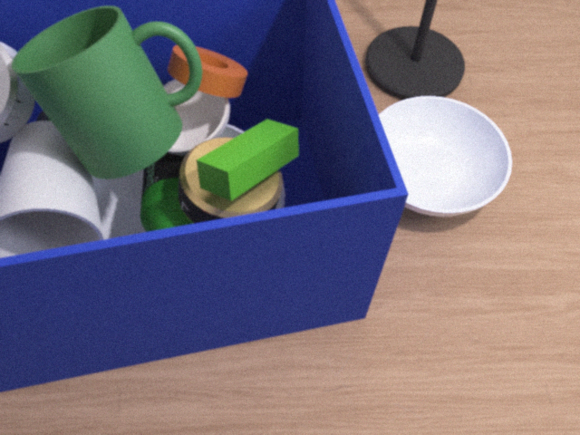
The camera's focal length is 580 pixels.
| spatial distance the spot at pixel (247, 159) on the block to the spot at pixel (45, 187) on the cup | 14.7 centimeters |
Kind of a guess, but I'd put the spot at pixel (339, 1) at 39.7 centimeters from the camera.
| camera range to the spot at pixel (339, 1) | 79.6 centimeters |
